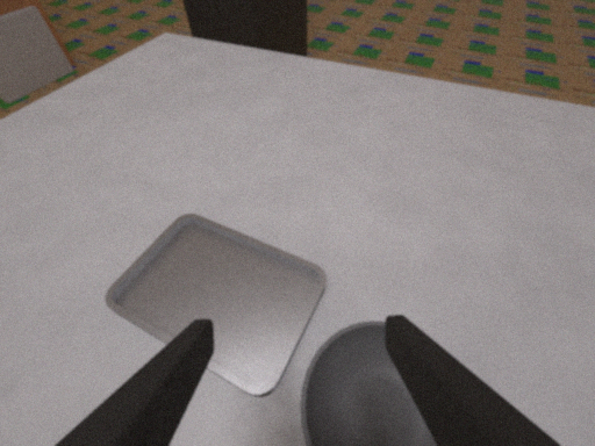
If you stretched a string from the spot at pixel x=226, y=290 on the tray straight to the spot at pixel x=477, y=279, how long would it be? 21.1 centimetres.
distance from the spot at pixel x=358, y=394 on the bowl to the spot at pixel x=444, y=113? 37.5 centimetres.
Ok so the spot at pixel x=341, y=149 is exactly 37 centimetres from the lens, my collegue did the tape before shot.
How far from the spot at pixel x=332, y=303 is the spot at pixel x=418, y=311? 6.8 centimetres.
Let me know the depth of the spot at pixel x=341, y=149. 37 centimetres.
